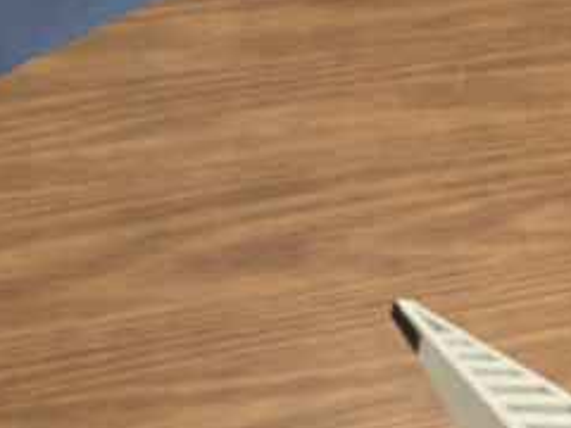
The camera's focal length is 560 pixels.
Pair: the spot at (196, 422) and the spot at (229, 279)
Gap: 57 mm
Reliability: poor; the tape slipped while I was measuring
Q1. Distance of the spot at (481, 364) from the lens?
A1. 112 mm

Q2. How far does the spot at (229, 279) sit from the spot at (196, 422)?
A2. 70 mm

